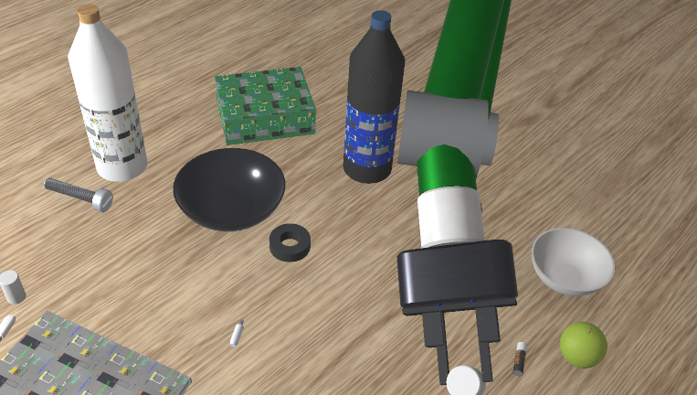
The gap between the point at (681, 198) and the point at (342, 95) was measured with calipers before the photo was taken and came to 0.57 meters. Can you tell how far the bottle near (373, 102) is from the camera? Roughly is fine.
1.05 meters
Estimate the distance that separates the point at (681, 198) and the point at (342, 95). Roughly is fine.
0.57 meters
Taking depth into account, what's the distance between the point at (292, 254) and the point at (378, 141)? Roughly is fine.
0.21 meters
